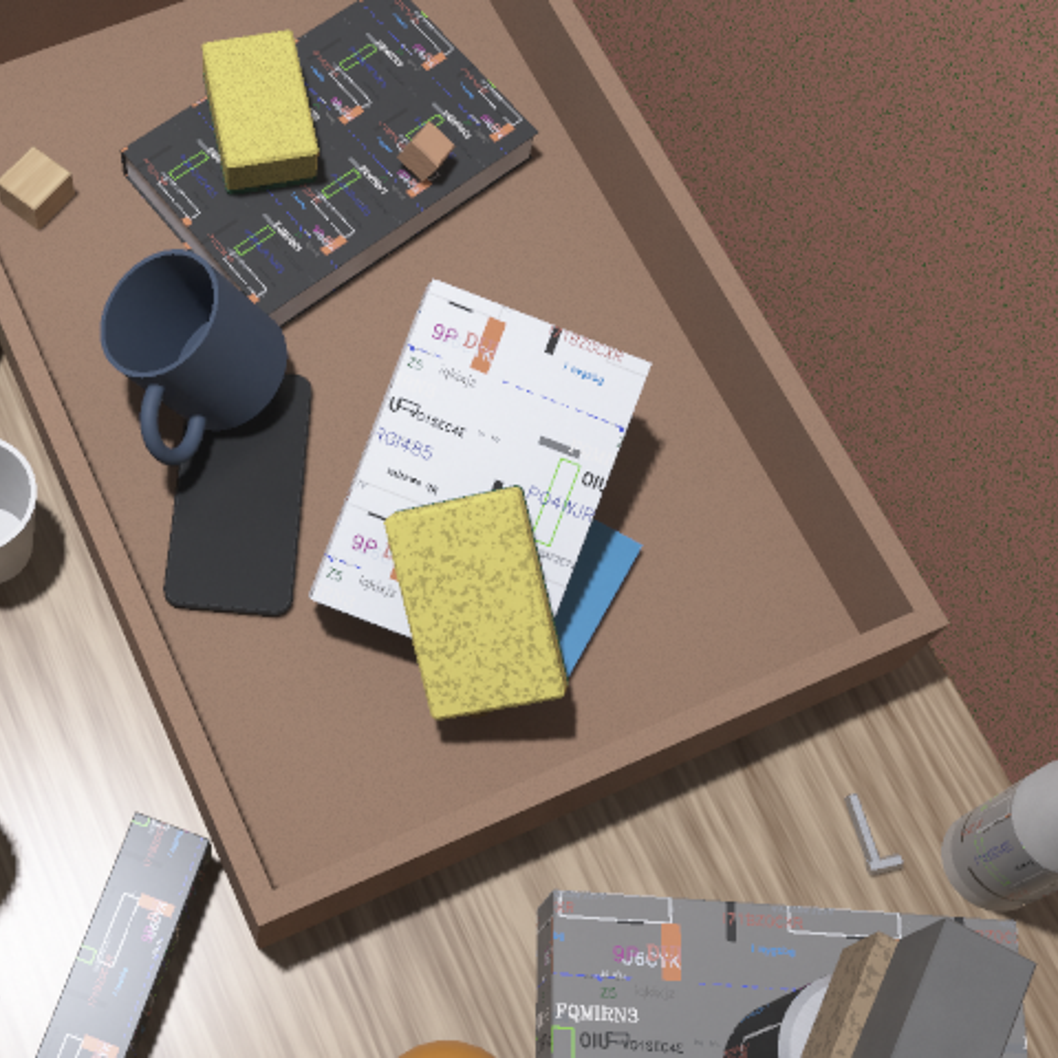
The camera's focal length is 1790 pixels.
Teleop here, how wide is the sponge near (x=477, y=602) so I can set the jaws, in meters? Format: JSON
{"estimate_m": 0.074}
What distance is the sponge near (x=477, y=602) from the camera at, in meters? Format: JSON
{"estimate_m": 0.944}
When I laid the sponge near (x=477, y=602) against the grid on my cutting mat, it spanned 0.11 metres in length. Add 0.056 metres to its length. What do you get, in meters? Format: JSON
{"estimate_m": 0.166}
